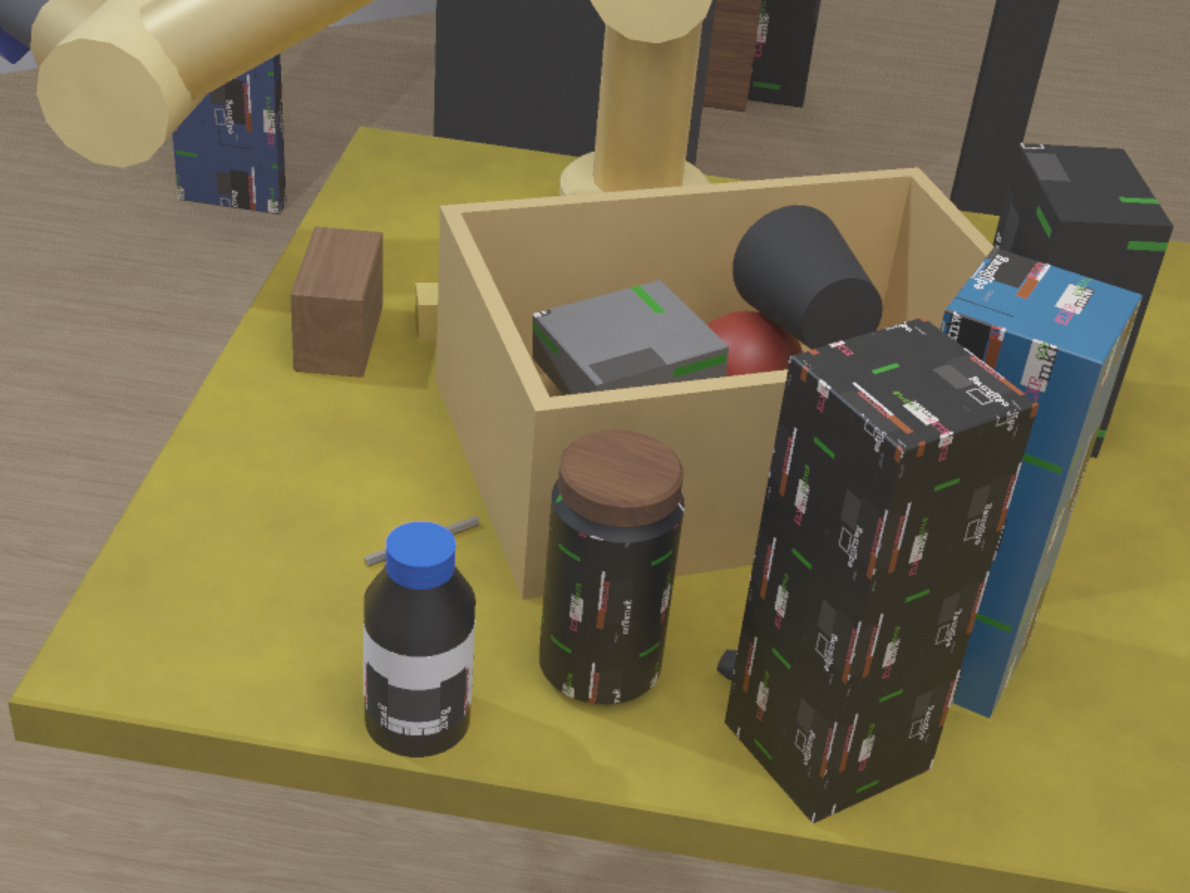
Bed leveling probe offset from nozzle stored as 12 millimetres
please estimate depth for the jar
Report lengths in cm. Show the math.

Actual span ≈ 13.3 cm
Edge pixels: (600, 703), (623, 431)
Span in pixels = √((623 - 600)² + (703 - 431)²) = 273 px
Focal length ≈ 1640 px
Depth = focal length · actual span / span in pixels = 1640 · 13.3 / 273 = 79.9 cm
